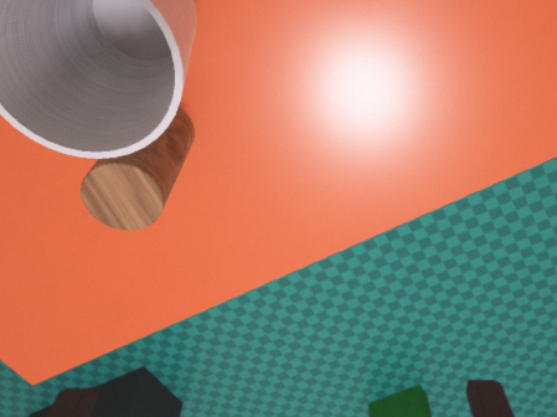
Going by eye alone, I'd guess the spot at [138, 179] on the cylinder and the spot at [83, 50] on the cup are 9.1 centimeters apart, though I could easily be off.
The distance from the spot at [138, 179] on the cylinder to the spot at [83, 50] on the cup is 7.3 centimeters.
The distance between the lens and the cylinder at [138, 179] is 23.6 centimeters.
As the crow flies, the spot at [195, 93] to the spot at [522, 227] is 139.8 centimeters.
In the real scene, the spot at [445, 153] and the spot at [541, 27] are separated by 8.6 centimeters, point to point.
